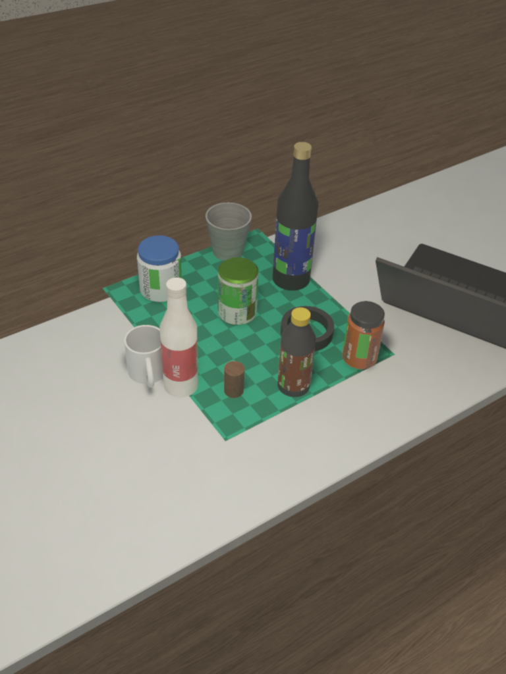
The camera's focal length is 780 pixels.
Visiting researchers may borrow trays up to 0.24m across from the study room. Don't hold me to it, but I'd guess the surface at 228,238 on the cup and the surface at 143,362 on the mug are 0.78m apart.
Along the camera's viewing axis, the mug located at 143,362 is 1.32m out.
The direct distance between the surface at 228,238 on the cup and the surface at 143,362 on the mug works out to 0.36m.
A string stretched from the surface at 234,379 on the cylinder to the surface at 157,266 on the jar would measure 0.28m.
